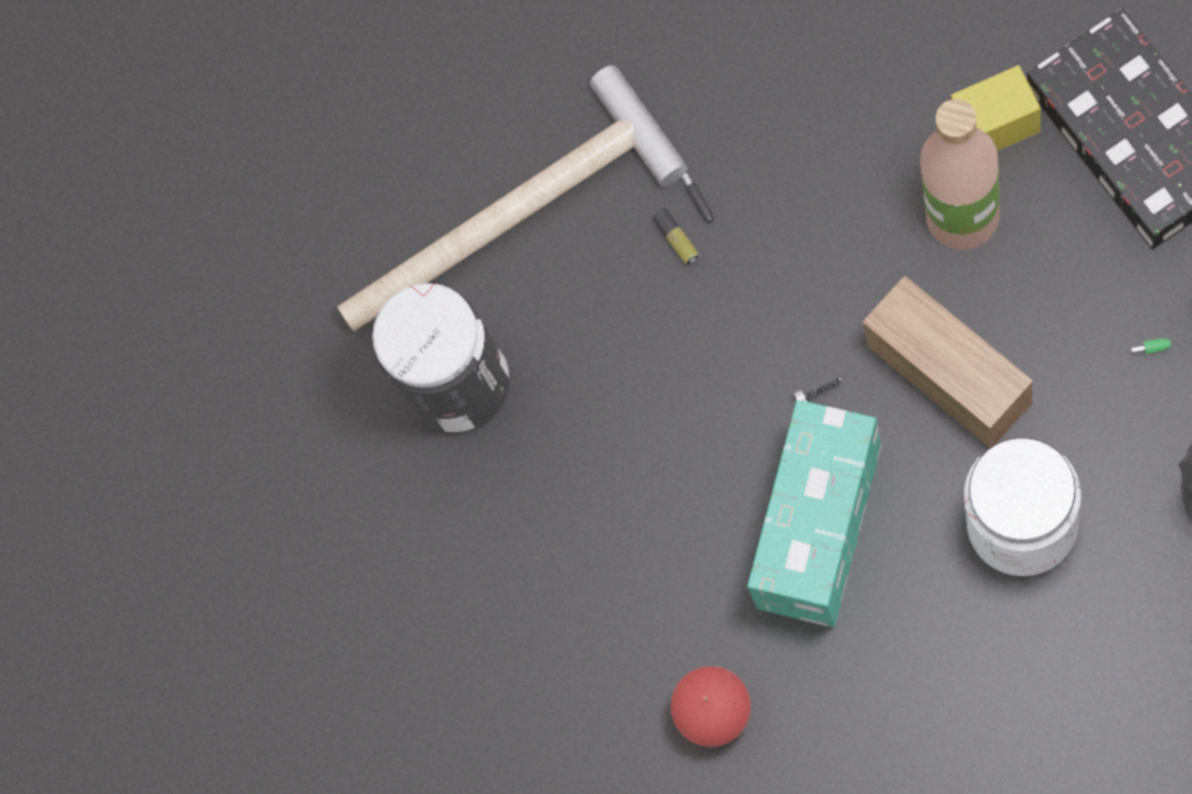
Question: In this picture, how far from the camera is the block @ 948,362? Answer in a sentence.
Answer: I'd say 2.42 metres.

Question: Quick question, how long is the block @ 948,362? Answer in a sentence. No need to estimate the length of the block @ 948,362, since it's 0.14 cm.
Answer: About 0.14 metres, going by the photo. Is 0.14 cm a typo?

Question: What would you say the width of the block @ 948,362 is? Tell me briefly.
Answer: 0.06 metres or so.

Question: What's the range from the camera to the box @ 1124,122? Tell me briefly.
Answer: About 2.48 metres from the camera.

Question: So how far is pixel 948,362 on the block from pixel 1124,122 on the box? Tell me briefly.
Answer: Just about 0.26 metres.

